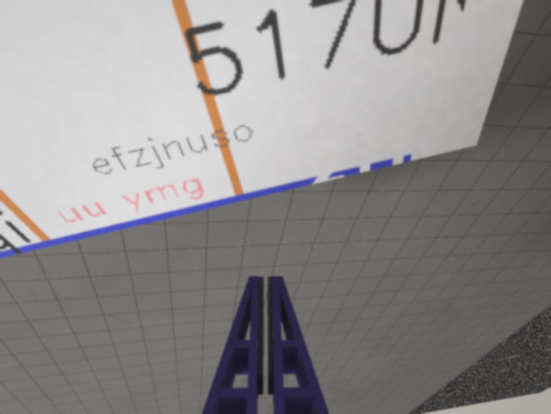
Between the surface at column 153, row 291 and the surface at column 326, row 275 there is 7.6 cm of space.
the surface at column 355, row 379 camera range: 28.4 cm
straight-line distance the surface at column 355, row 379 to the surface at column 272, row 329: 23.2 cm
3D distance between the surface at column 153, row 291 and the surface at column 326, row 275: 7.6 cm
